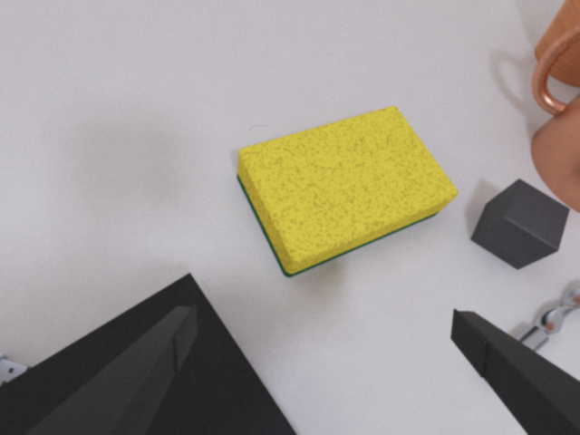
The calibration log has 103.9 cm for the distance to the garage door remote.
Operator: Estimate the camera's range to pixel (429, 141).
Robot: I'd say 27.1 cm.
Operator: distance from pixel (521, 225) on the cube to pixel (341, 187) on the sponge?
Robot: Just about 10.3 cm.
